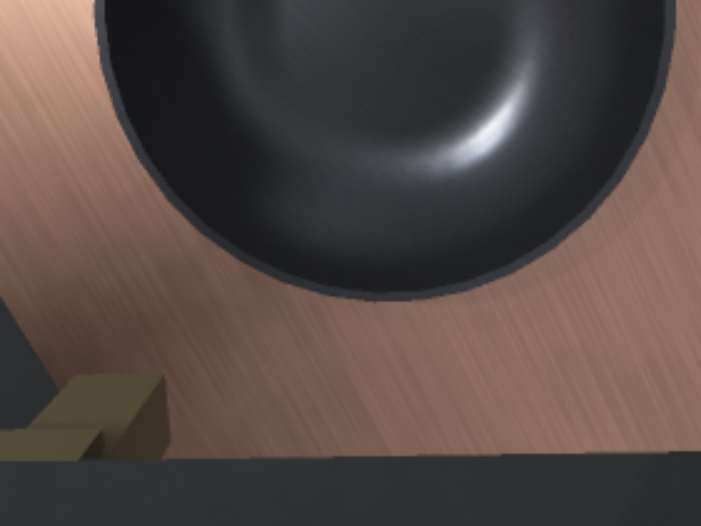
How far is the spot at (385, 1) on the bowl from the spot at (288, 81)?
The distance is about 40 millimetres.
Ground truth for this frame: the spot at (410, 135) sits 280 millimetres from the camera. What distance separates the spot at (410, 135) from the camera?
280 millimetres.
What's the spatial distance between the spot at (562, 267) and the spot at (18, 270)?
I get 188 millimetres.
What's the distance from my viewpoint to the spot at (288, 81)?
The depth is 279 millimetres.
